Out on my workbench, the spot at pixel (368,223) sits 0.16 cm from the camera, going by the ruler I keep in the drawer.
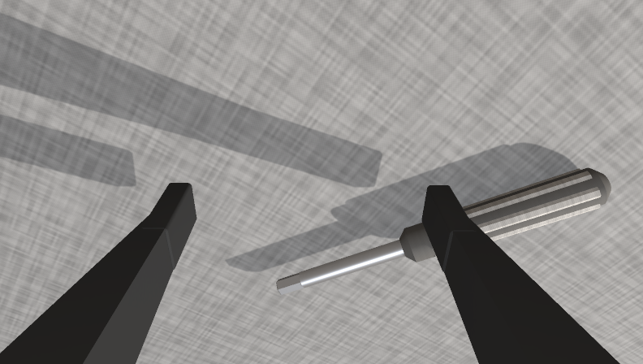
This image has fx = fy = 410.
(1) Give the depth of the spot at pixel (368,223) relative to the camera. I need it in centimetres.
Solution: That 0.16 cm doesn't fit this picture. I'd estimate 15.1 cm.
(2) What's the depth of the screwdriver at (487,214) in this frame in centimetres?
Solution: about 13.8 cm
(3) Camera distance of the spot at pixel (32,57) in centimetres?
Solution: about 11.6 cm
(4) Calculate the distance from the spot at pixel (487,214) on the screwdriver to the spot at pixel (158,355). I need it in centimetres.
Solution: about 15.9 cm
